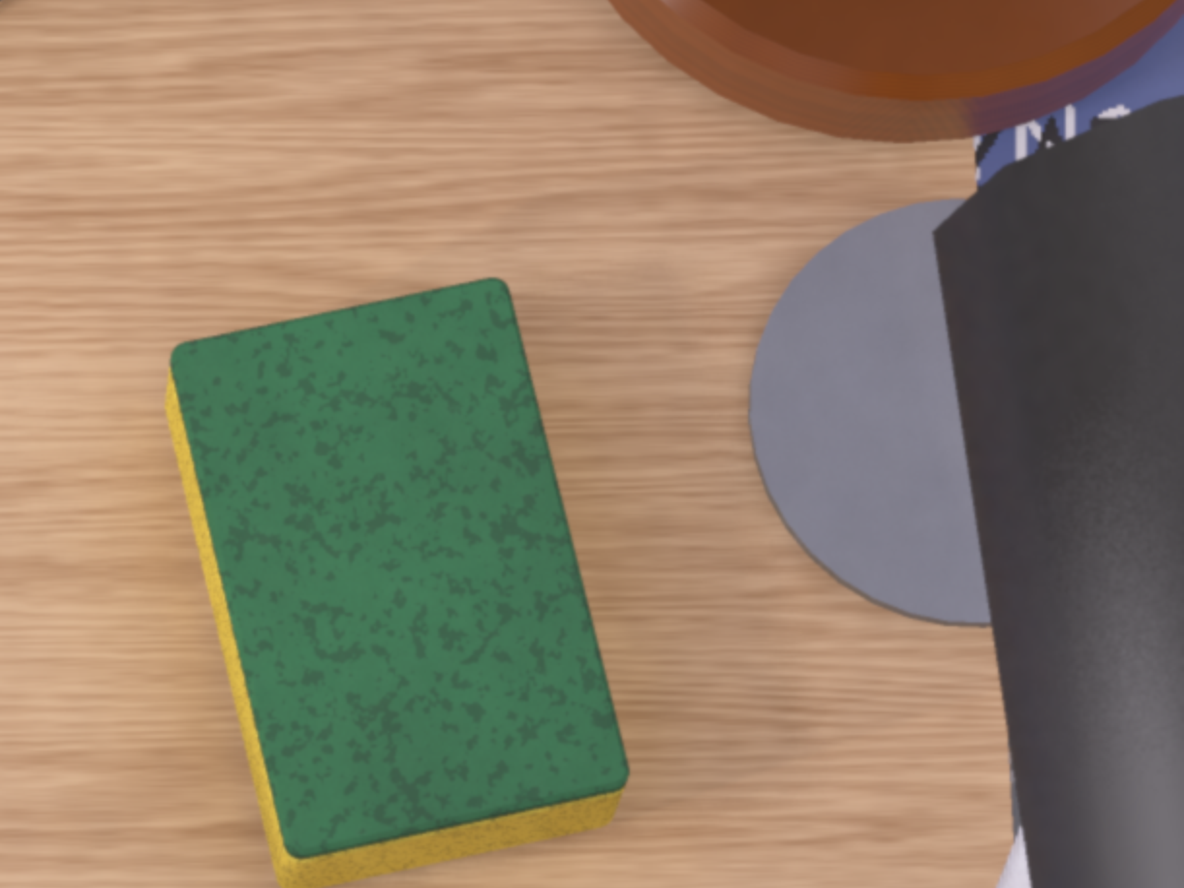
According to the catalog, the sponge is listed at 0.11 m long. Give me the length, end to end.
It's 0.11 m, as stated.
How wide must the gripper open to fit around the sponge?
0.07 m
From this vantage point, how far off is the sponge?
It's 1.53 m away.
